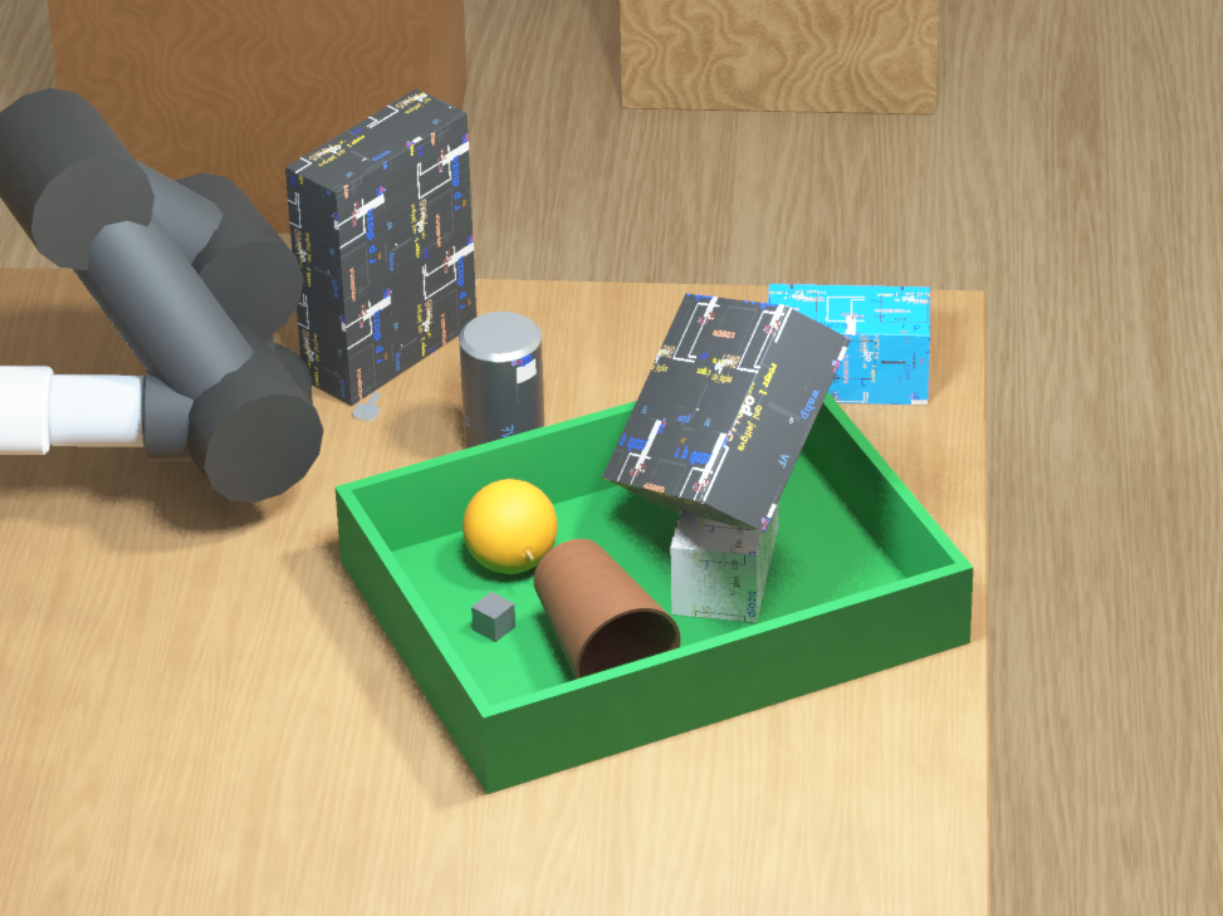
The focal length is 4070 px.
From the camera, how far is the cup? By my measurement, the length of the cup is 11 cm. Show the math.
Real size = 11.0 cm (your figure)
Edges: (574, 539), (631, 662)
Apparent size = sqrt((631 - 574)^2 + (662 - 539)^2) = 136 px
Depth = focal length * real size / apparent size = 4070 * 11.0 / 136 = 329.2 cm
